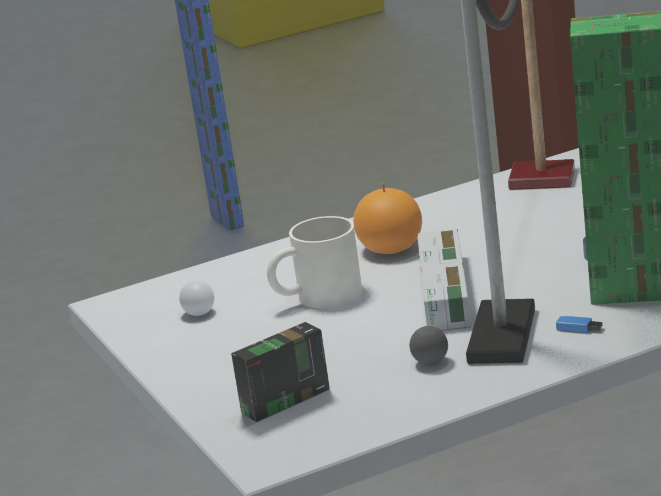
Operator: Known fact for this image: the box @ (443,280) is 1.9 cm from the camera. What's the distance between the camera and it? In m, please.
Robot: 1.9 cm can't be right. It looks like about 1.9 metres.
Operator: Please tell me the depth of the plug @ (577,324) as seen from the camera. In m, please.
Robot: ~1.82 metres
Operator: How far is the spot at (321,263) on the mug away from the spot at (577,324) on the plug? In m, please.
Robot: ~0.3 metres
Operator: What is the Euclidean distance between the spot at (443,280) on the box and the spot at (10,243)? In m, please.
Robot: ~2.17 metres
